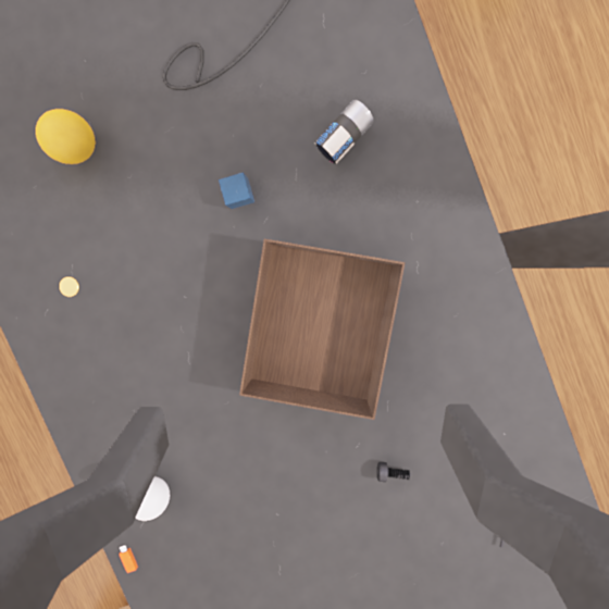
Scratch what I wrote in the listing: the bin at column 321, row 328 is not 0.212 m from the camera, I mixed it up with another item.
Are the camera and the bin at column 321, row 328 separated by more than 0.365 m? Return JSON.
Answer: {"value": true}
